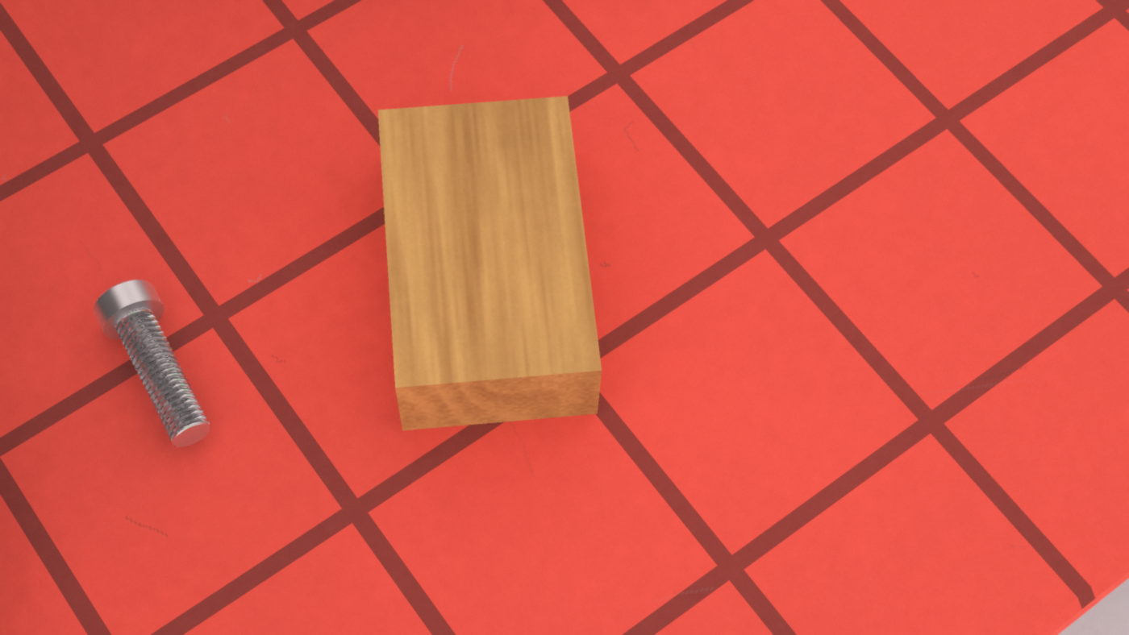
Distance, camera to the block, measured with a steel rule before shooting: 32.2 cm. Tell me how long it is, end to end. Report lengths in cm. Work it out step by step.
Depth ≈ 32.2 cm, as given
Endpoints: (478, 102), (501, 421)
Span in pixels = sqrt((501 - 478)^2 + (421 - 102)^2) = 320 px
Focal length ≈ 1650 px
True span = depth * span in pixels / focal length = 32.2 * 320 / 1650 = 6.2 cm
